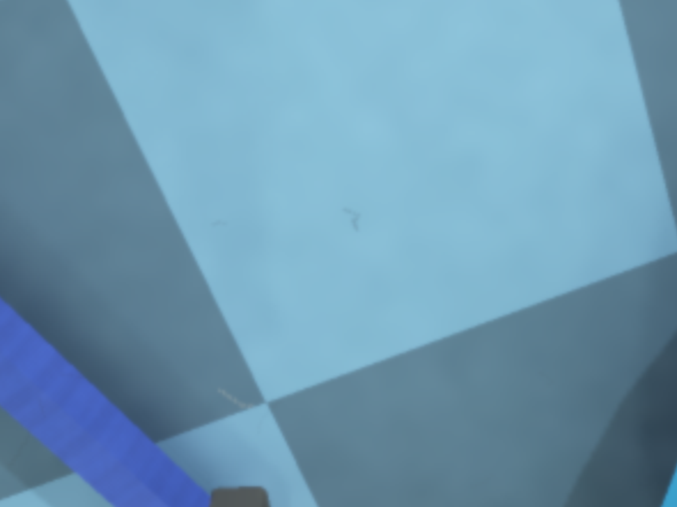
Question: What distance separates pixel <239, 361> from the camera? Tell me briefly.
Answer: 124 millimetres from the camera.

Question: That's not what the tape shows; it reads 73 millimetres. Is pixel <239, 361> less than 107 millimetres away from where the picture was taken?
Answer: yep

